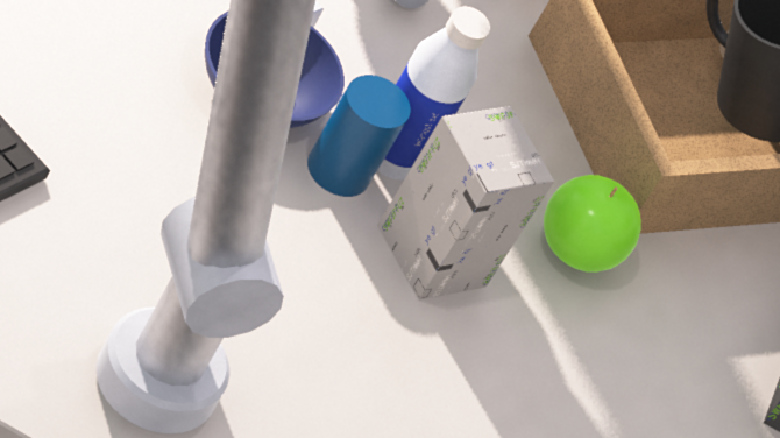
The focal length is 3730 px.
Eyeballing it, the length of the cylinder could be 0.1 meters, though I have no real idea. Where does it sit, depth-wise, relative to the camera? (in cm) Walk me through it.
Physical size: about 9.5 cm
Edge pixels: (328, 190), (389, 81)
Size in the image = sqrt((389 - 328)^2 + (190 - 81)^2) = 125 px
Distance from the camera = focal length * physical size / size in the image = 3730 * 9.5 / 125 = 283.5 cm
